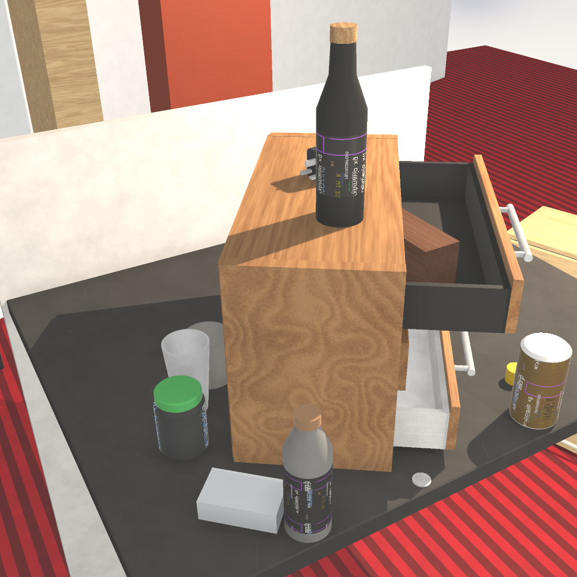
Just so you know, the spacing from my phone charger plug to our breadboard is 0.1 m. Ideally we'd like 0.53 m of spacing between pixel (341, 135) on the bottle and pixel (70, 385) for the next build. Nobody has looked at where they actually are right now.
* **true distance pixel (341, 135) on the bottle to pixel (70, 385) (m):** 0.579
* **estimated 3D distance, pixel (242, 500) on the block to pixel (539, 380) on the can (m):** 0.419
